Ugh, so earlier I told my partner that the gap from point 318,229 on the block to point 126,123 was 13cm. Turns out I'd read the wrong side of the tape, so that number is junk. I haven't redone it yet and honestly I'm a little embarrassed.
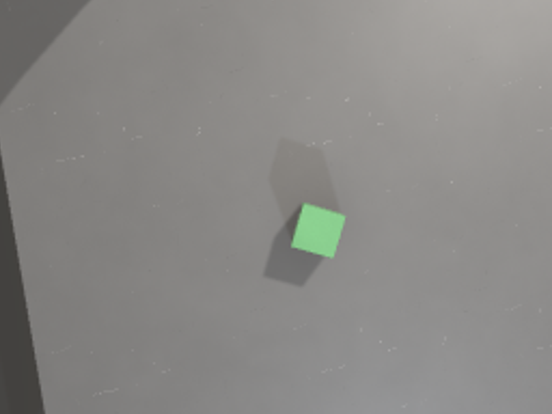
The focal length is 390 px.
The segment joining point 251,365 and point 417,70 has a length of 27cm.
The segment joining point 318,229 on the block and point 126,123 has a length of 16cm.
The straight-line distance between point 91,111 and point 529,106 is 34cm.
